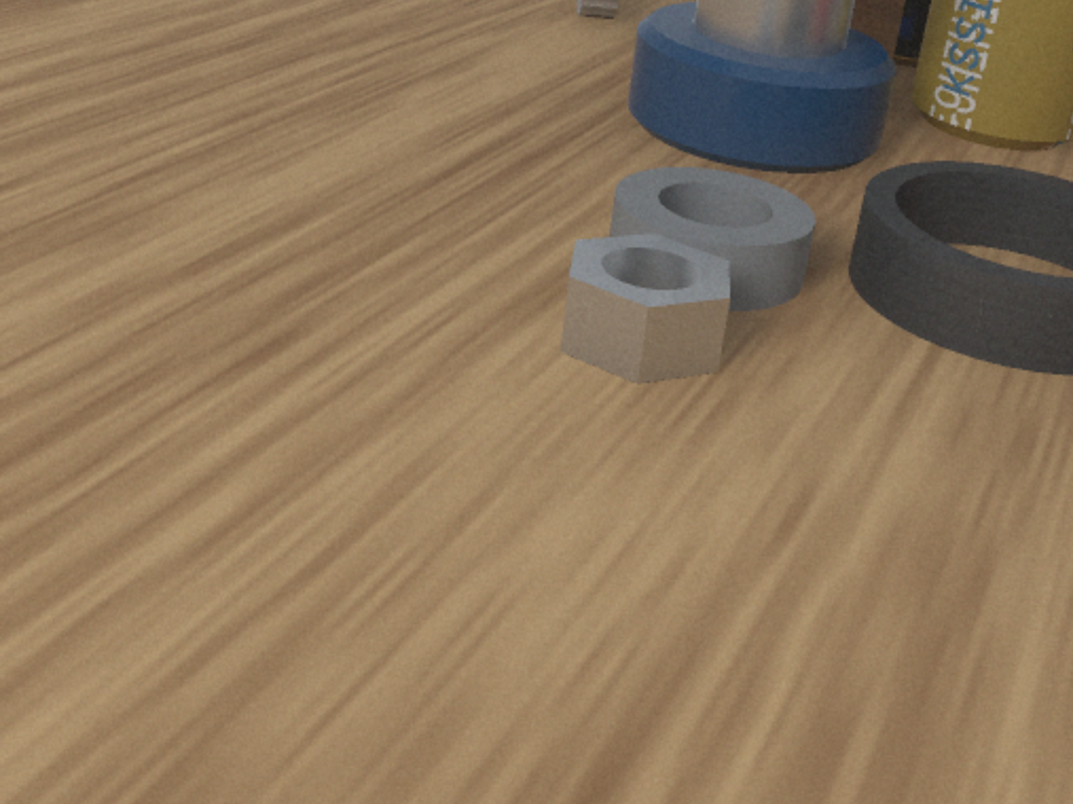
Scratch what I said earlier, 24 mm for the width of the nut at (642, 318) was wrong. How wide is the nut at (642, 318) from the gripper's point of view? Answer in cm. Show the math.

Distance from the camera ≈ 34.5 cm
Edge pixels: (568, 297), (725, 319)
Apparent size = √((725 - 568)² + (319 - 297)²) = 159 px
Focal length ≈ 1460 px
Real size = distance from the camera · apparent size / focal length = 34.5 · 159 / 1460 = 3.8 cm
